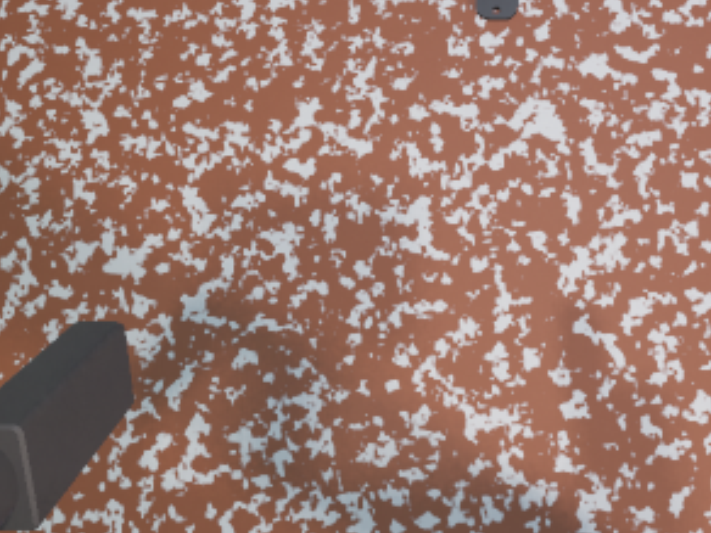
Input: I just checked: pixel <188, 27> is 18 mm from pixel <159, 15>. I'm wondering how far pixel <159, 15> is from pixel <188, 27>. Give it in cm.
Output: 1.8 centimetres.
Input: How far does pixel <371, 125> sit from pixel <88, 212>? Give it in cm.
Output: Approx. 15 centimetres.
